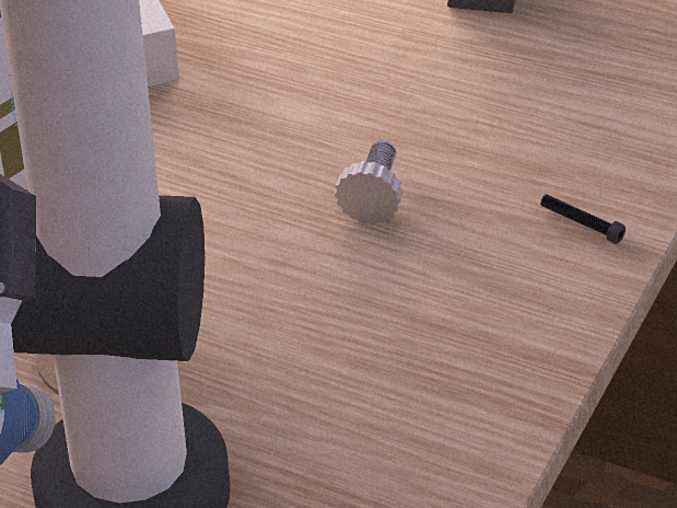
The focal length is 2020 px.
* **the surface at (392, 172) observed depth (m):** 1.45
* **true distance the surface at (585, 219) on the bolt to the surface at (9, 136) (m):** 0.42
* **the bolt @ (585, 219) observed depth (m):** 1.46
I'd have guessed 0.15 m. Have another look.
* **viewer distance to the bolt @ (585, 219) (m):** 1.46
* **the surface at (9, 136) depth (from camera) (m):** 1.35
